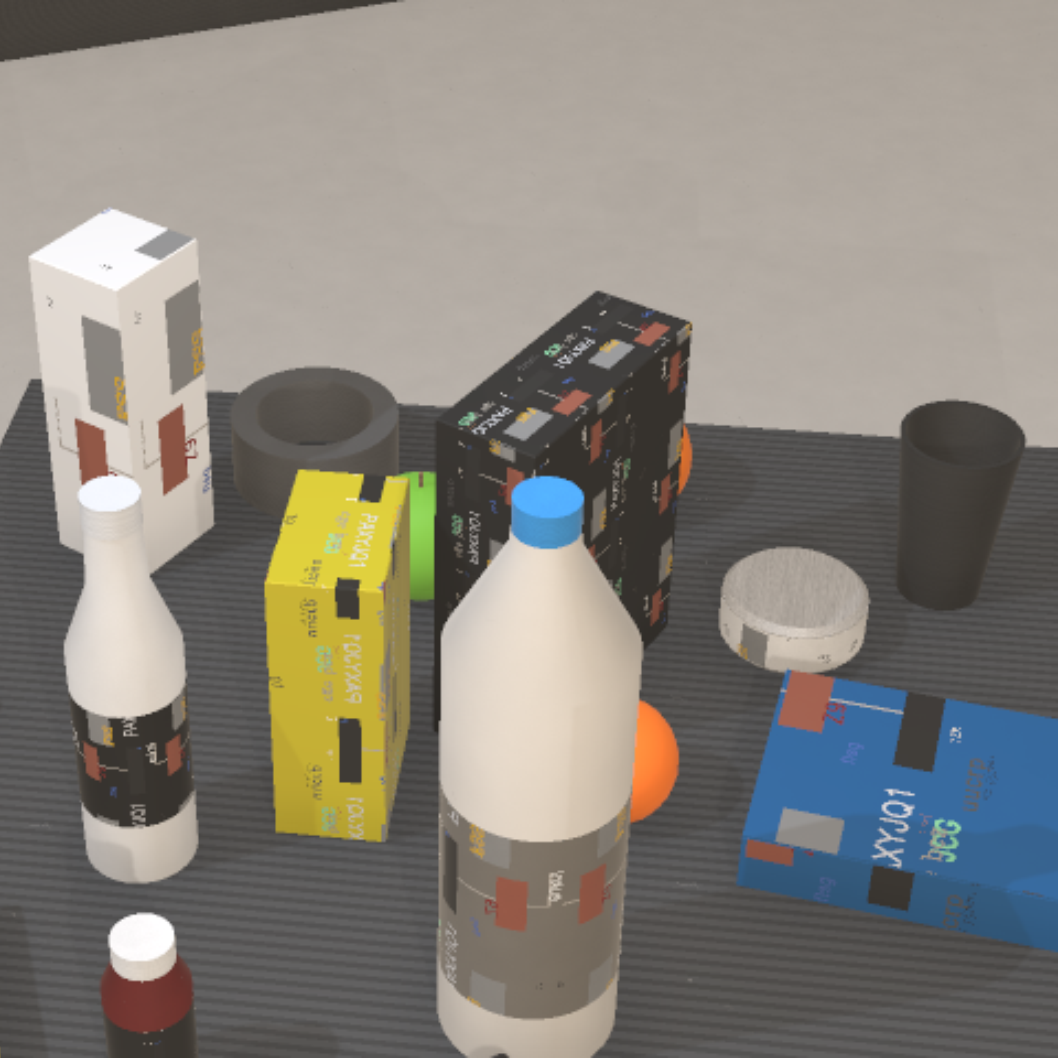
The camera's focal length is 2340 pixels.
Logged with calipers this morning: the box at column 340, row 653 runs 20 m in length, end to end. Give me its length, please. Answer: It looks closer to 20 centimeters, so I'd double-check that 20 m.
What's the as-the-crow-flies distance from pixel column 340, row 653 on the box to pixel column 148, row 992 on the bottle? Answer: 21 centimeters
